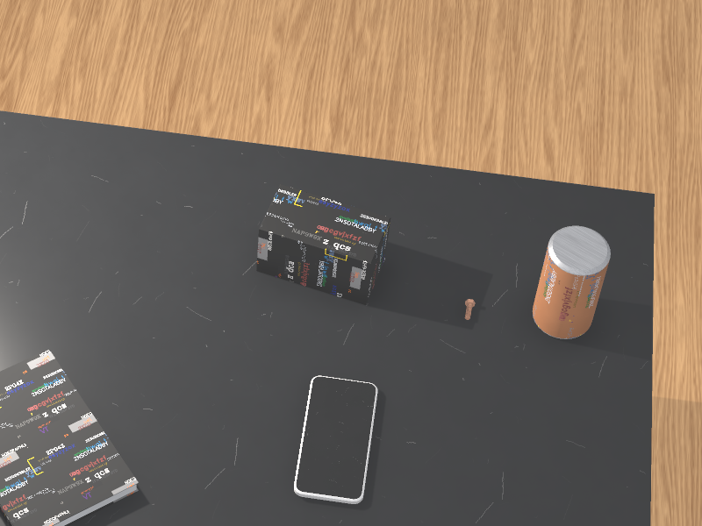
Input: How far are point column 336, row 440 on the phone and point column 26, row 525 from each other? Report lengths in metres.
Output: That's roughly 0.33 m.
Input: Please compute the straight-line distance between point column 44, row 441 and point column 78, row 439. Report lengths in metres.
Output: Looks like 0.03 m.
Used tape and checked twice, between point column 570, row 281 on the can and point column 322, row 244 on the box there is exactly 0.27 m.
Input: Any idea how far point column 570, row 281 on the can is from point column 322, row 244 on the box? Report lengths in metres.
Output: 0.27 m
